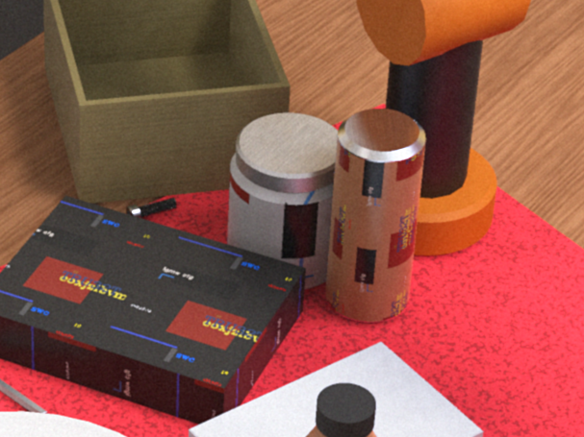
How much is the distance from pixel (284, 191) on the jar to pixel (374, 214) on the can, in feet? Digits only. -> 0.2
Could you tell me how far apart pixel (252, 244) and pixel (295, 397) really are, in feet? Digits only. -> 0.5
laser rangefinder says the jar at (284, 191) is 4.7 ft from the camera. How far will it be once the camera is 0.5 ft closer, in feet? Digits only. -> 4.2
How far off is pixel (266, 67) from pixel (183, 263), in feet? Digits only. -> 0.6
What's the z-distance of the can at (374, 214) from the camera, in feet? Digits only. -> 4.6
